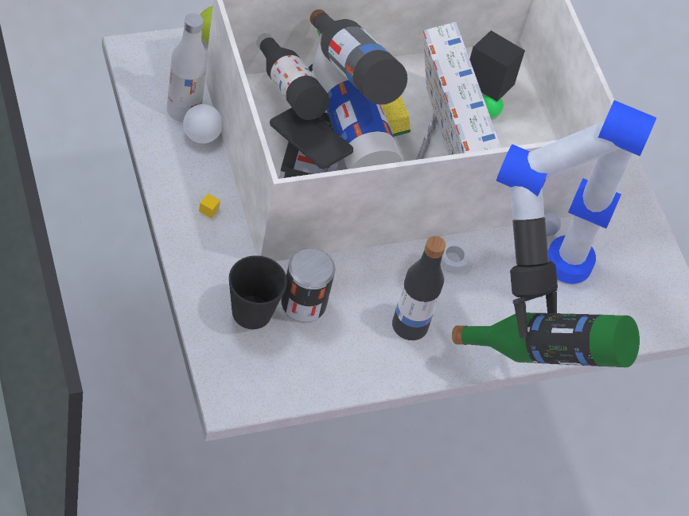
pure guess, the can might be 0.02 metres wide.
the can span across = 0.07 metres
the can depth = 2.82 metres
